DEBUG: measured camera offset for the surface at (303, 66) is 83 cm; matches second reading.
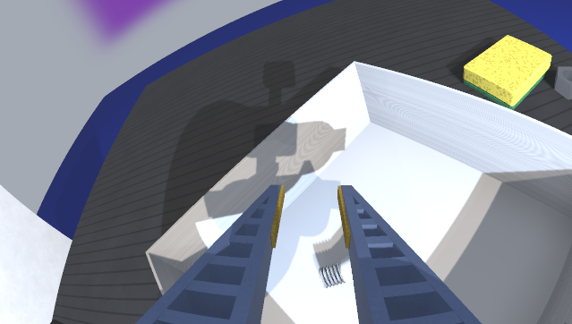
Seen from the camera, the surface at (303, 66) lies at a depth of 83 cm.
